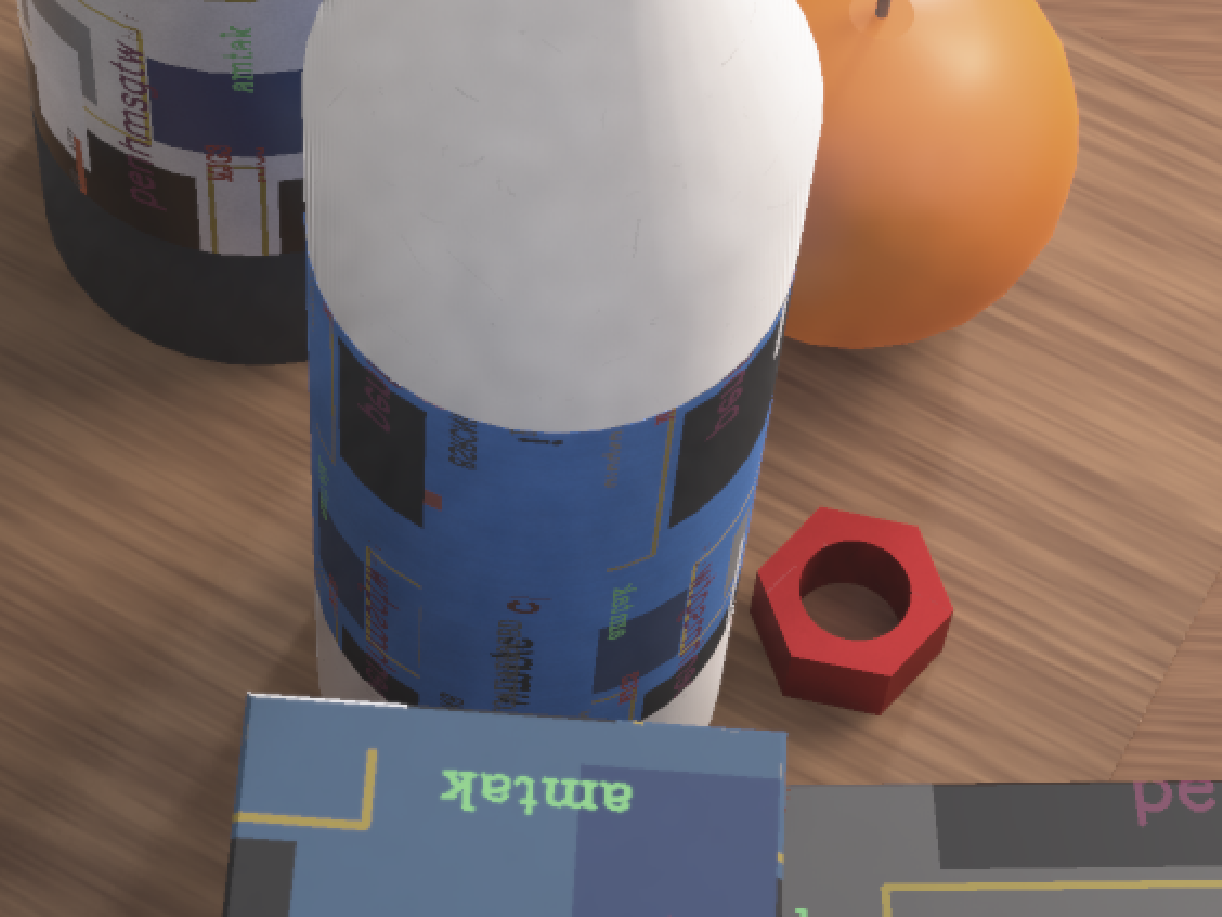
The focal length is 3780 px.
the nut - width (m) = 0.036
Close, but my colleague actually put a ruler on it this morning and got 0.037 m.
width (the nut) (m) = 0.037
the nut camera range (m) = 0.727
